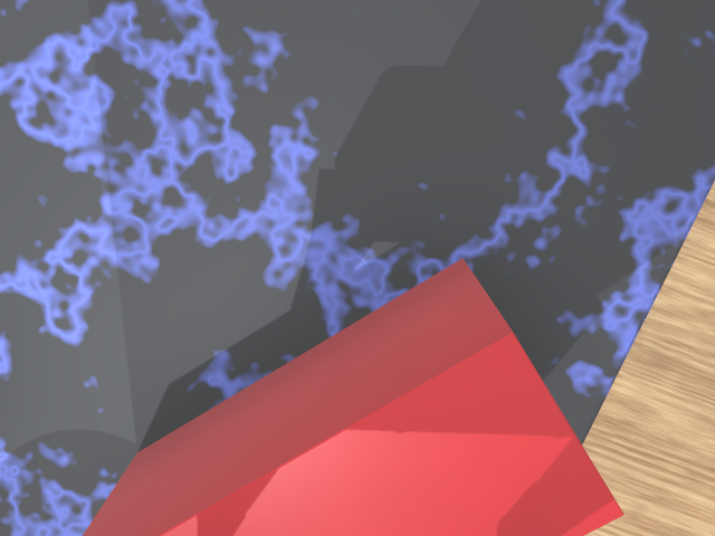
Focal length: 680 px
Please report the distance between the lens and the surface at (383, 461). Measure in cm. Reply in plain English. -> The depth at the surface at (383, 461) is 16.2 centimetres.
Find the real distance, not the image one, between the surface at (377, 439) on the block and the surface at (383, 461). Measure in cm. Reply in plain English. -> The vector from the surface at (377, 439) on the block to the surface at (383, 461) has a length of 0.6 centimetres.
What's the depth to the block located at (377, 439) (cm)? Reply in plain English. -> Relative to the camera, the block located at (377, 439) sits at a depth of 16.1 centimetres.
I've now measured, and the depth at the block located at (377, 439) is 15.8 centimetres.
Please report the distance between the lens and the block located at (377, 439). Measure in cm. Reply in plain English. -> The camera is separated from the block located at (377, 439) by 15.8 centimetres.
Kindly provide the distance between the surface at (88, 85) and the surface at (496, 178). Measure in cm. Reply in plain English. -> The 3D distance between the surface at (88, 85) and the surface at (496, 178) comes to 13.5 centimetres.
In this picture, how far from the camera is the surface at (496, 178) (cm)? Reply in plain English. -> In camera coordinates, the surface at (496, 178) has a depth of 22.3 centimetres.
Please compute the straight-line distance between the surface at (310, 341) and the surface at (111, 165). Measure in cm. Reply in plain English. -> The segment joining the surface at (310, 341) and the surface at (111, 165) has a length of 8.8 centimetres.
